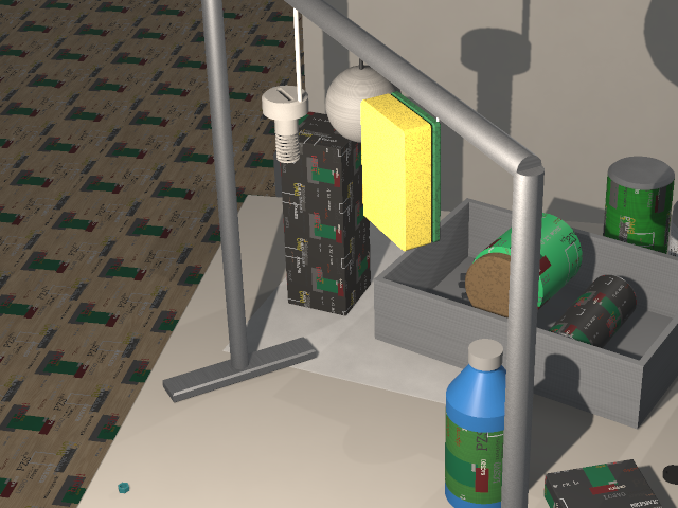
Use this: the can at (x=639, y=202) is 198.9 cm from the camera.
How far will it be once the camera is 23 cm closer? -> 175.9 cm
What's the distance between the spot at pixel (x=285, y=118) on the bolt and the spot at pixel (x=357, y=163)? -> Roughly 45.3 cm
